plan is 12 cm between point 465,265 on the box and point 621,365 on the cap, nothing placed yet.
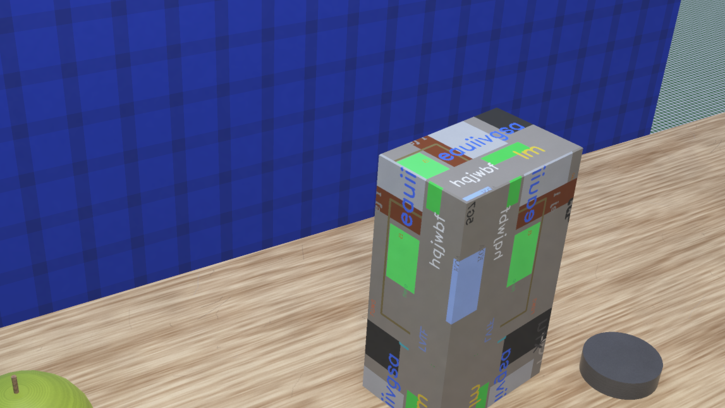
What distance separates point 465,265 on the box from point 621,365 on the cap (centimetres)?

16.8 cm

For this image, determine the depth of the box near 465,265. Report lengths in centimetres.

50.5 cm

